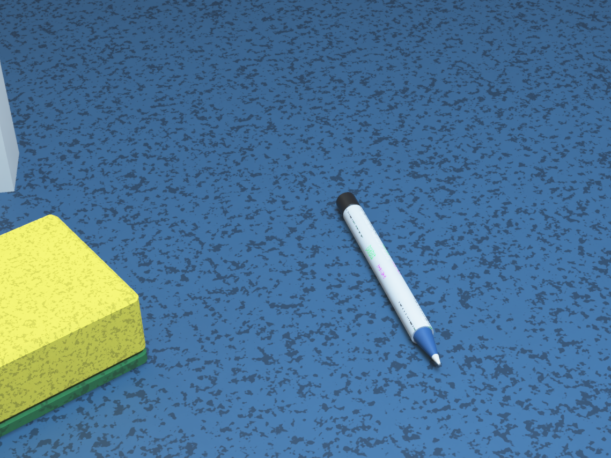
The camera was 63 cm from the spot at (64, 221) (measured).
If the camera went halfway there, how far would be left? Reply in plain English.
That would be 31.5 cm.
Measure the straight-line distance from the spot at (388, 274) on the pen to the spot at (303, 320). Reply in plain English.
Straight line: 4.7 cm.
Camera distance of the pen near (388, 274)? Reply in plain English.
57 cm from the camera.
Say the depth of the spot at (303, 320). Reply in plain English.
That's 56.1 cm.
